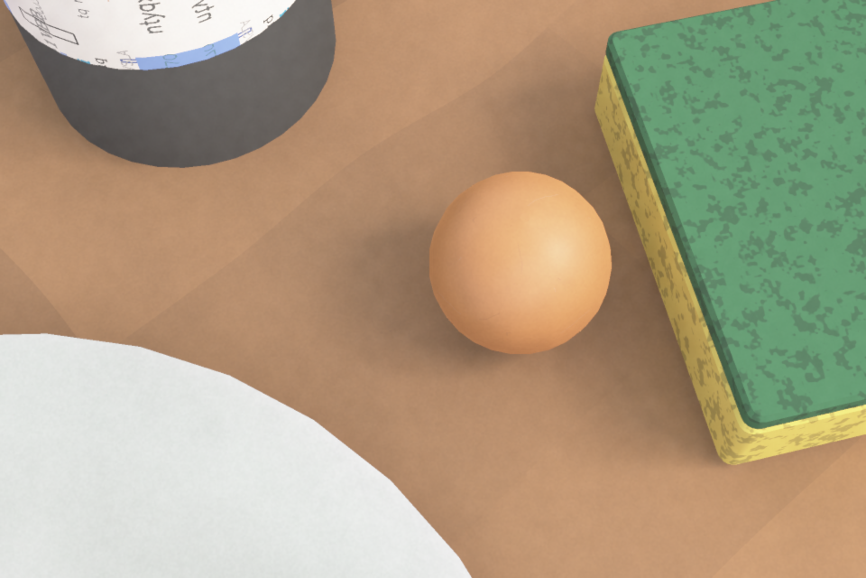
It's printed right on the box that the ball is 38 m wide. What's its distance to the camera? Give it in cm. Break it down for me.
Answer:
38 m can't be right, so I'll go by the picture.
Physical size ≈ 3.8 cm
Endpoints: (429, 262), (611, 262)
Apparent size = 611 - 429 = 182 px
Focal length ≈ 1180 px
Distance = focal length × physical size / apparent size = 1180 × 3.8 / 182 = 24.6 cm
